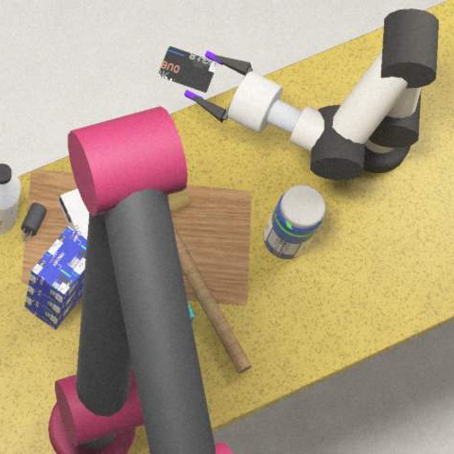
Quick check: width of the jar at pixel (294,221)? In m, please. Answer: 0.08 meters
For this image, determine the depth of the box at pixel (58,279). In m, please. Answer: 2.69 meters
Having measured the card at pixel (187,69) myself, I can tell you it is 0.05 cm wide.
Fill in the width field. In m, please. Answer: I think there's been a mix-up: it looks like 0.05 meters, not 0.05 cm.
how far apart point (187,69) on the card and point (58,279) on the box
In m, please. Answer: 0.43 meters
